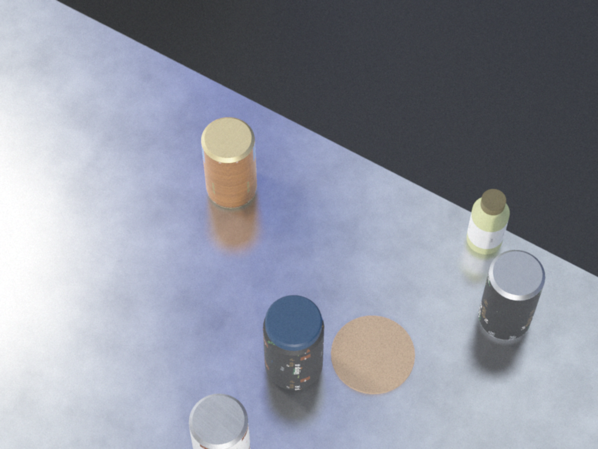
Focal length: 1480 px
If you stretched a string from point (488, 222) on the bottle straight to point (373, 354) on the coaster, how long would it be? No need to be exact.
0.2 metres

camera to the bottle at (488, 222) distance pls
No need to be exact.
1.8 metres

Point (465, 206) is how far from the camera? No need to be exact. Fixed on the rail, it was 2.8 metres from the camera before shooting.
2.8 metres

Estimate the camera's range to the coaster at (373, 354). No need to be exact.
1.8 metres

